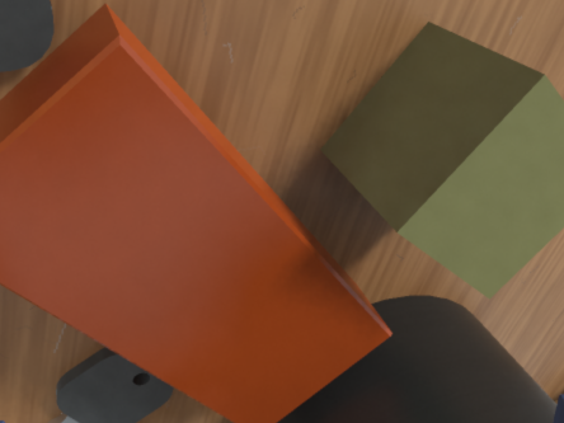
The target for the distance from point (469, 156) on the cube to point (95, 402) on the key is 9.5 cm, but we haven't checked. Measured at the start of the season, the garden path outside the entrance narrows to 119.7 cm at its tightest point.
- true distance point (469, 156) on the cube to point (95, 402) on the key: 9.7 cm
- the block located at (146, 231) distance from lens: 8.8 cm
